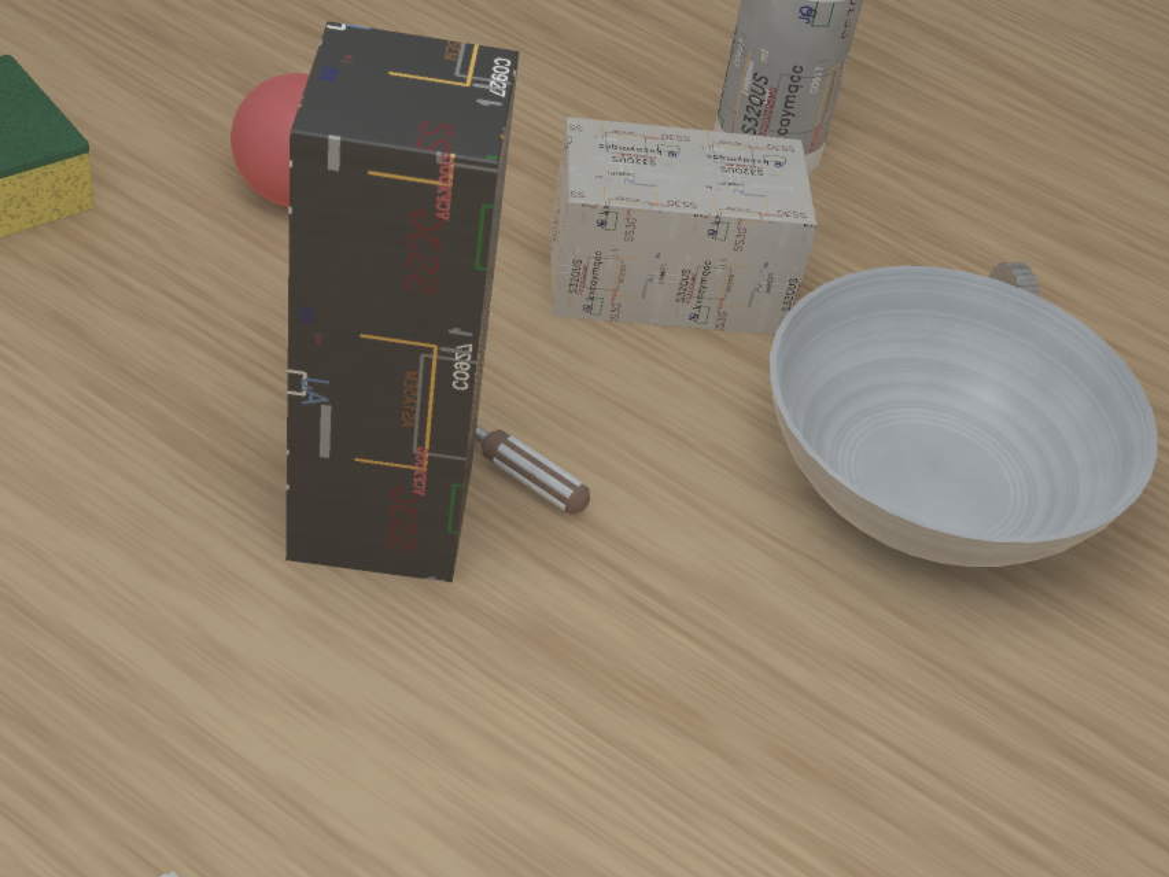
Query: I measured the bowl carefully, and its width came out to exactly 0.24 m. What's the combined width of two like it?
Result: 0.48 m
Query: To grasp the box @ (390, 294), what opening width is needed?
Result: 0.1 m
